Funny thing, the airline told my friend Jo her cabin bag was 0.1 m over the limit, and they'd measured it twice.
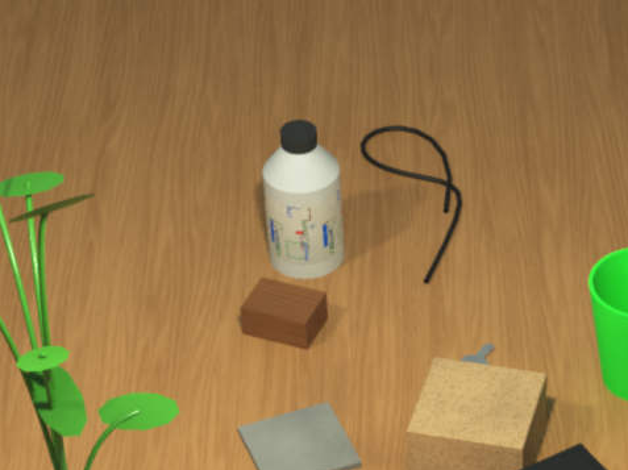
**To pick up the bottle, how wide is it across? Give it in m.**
0.06 m.

